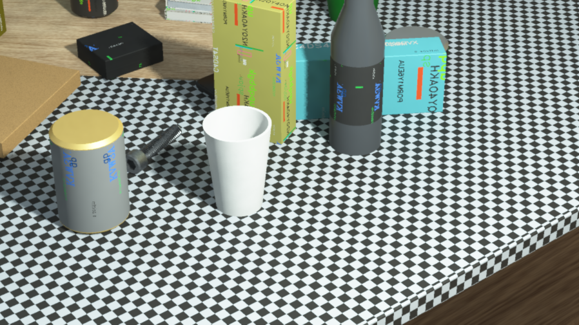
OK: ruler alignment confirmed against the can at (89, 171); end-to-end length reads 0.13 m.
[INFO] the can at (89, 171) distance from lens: 1.25 m
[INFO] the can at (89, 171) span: 0.13 m
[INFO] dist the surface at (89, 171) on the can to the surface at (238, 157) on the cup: 0.15 m
